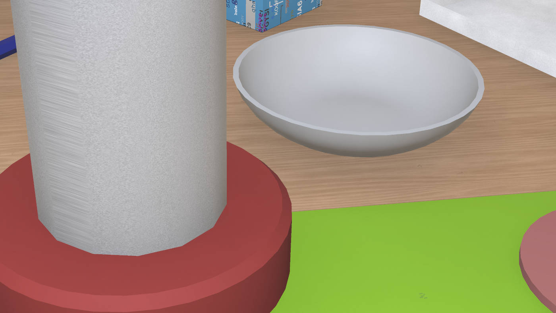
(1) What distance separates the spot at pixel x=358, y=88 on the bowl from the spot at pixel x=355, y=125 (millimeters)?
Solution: 43
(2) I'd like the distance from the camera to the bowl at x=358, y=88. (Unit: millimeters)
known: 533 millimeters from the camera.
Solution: 533
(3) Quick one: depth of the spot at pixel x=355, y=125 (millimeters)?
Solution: 497
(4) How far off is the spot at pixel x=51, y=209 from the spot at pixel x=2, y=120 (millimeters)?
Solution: 172
